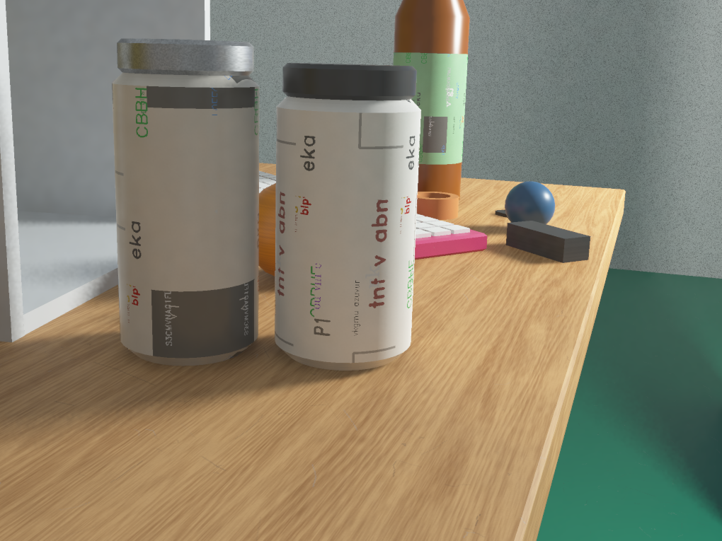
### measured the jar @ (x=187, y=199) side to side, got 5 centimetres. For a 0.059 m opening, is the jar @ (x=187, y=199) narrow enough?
Yep.

